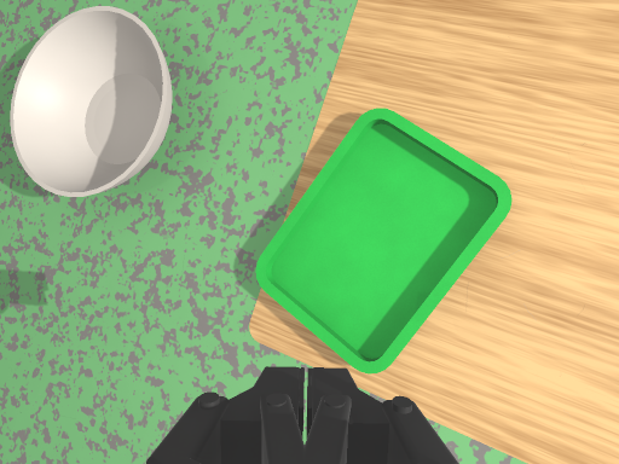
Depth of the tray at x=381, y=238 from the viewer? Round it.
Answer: About 25 centimeters from the camera.
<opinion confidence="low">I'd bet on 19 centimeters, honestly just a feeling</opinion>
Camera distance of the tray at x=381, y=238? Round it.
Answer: About 25 centimeters.
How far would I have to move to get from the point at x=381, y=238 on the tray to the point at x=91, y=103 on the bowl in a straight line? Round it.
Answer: That's roughly 24 centimeters.
